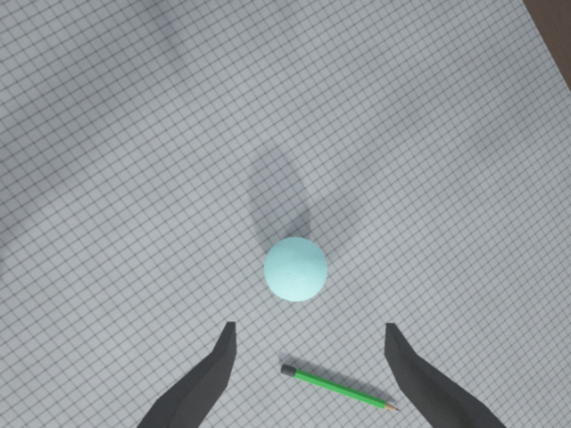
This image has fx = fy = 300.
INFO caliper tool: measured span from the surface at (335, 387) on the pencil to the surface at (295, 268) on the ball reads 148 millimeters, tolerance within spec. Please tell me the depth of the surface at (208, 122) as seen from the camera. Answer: 280 millimeters
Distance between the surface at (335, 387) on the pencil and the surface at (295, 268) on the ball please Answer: 148 millimeters
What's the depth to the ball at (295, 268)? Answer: 240 millimeters
